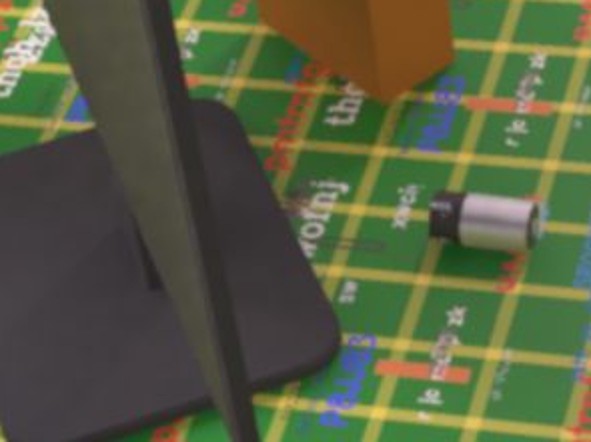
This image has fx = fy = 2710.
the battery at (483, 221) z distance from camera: 1321 mm.
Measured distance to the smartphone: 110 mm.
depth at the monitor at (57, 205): 1390 mm.
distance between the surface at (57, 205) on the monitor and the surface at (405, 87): 196 mm.
